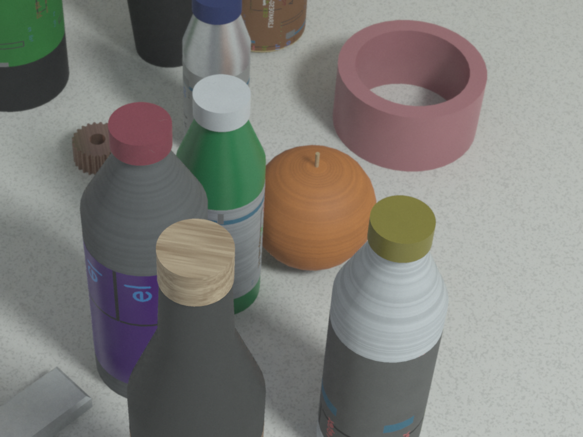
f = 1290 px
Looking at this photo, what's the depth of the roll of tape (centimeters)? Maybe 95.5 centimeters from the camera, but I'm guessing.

The depth is 89.8 centimeters.

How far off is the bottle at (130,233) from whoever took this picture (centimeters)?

The bottle at (130,233) sits about 62.3 centimeters away.

